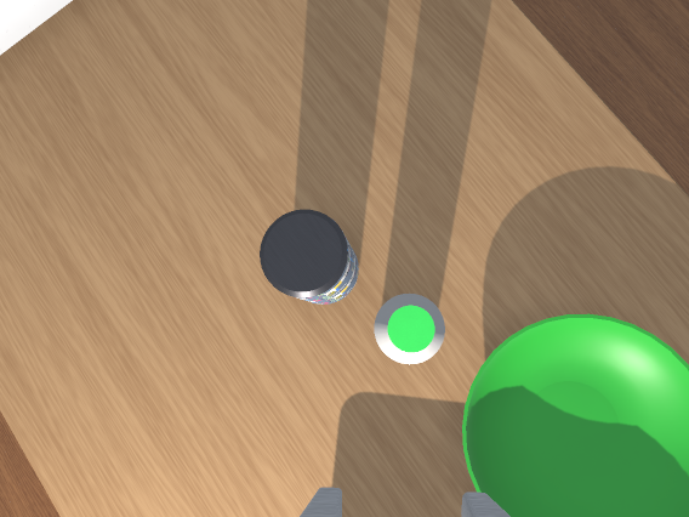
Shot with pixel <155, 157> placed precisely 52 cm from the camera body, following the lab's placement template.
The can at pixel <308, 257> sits 37.4 cm from the camera.
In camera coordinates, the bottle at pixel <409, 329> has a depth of 33 cm.
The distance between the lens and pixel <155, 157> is 52 cm.
